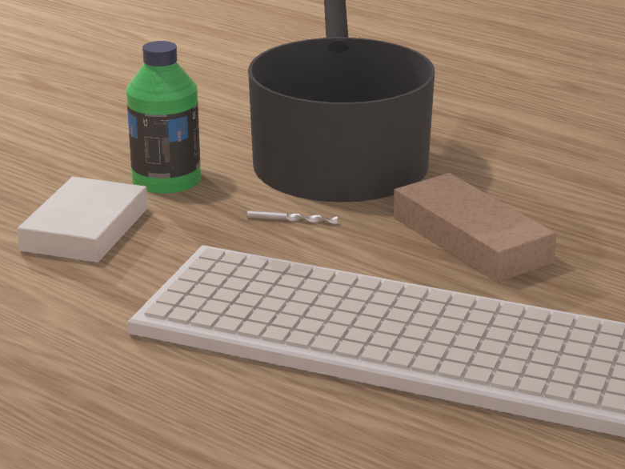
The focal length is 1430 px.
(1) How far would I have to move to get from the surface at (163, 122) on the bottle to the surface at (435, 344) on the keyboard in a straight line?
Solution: Roughly 0.364 m.
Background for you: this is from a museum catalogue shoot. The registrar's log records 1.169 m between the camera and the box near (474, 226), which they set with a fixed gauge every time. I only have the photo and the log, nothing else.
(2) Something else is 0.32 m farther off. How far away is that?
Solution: 1.489 m.
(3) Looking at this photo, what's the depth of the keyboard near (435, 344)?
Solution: Roughly 1.029 m.
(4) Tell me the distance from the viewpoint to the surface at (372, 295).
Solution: Roughly 1.098 m.
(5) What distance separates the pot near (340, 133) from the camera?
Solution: Roughly 1.243 m.
